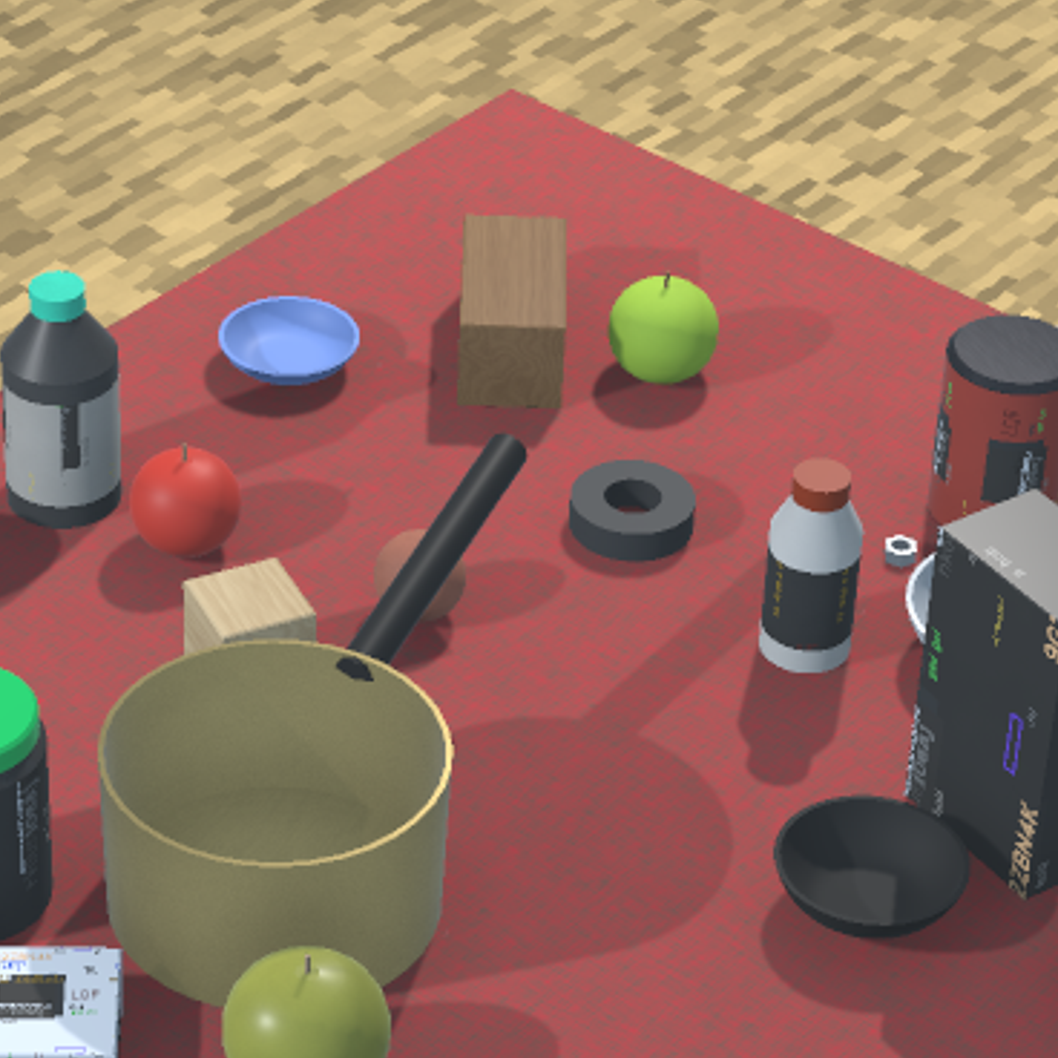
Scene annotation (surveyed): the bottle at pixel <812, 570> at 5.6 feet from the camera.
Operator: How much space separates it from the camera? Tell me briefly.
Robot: 5.6 feet, going by the figure you gave.
